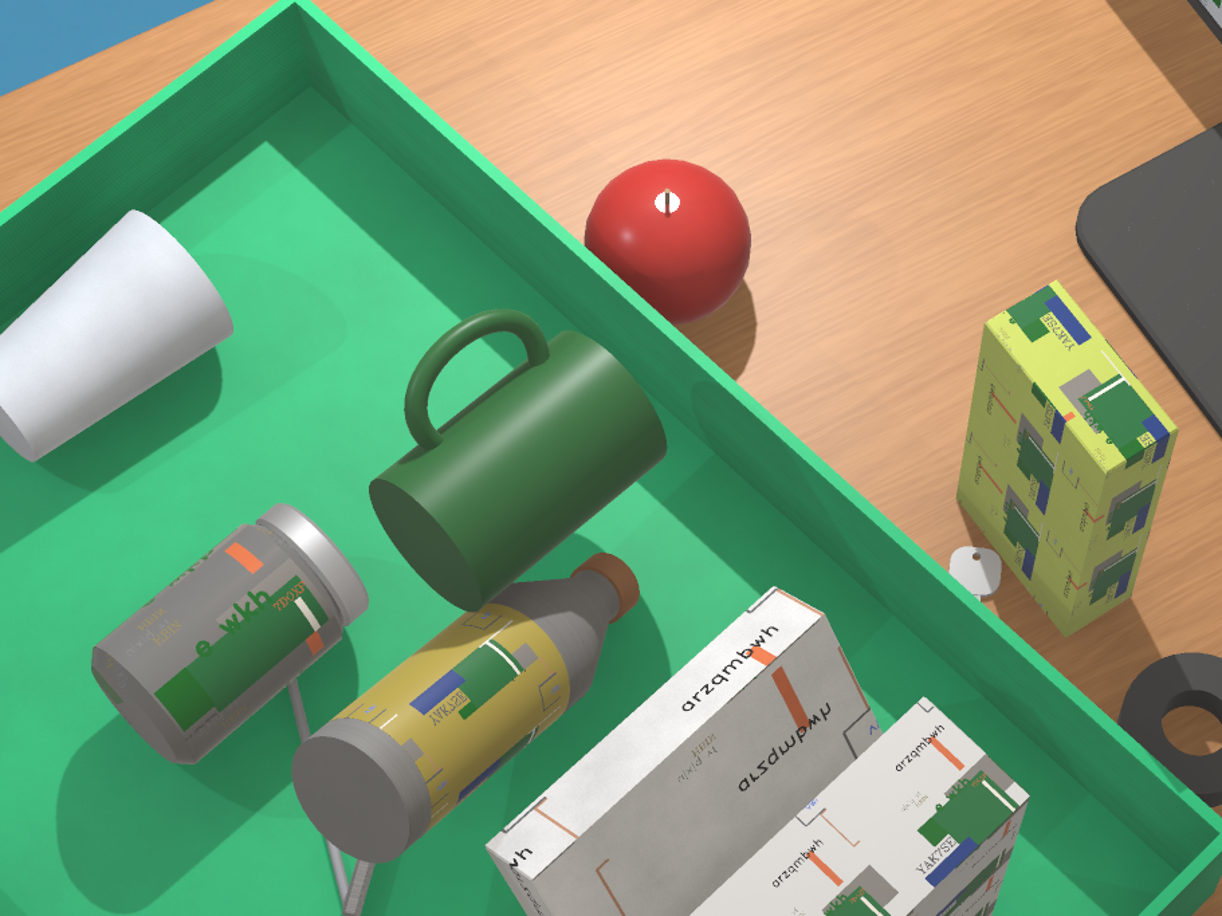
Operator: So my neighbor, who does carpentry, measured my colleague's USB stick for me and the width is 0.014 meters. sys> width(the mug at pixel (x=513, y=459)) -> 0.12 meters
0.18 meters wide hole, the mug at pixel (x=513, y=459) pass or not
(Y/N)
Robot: Y
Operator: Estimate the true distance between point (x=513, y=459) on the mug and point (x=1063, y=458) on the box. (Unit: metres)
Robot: 0.23 meters
